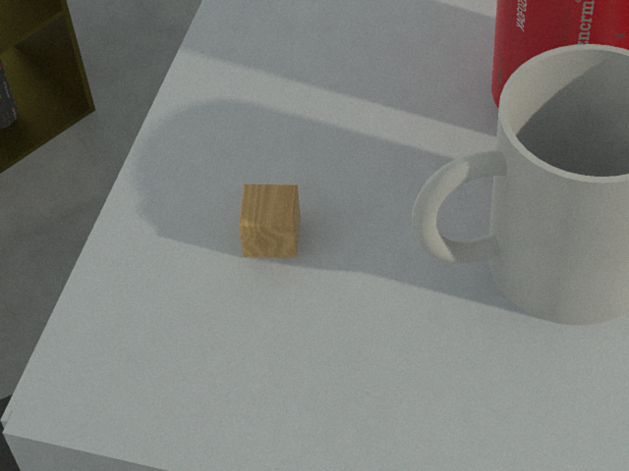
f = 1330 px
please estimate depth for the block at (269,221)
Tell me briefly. That's 57.4 cm.
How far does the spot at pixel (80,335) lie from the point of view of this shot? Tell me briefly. It's roughly 57.2 cm from the lens.
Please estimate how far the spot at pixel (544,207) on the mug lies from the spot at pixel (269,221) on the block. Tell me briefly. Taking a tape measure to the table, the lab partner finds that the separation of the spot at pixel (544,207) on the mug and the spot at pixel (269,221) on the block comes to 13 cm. 13 cm
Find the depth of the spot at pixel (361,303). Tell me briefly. It's 59.3 cm away.
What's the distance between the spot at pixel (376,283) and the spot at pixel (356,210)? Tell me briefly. I get 4.4 cm.
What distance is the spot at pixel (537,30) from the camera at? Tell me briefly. The depth is 58.8 cm.
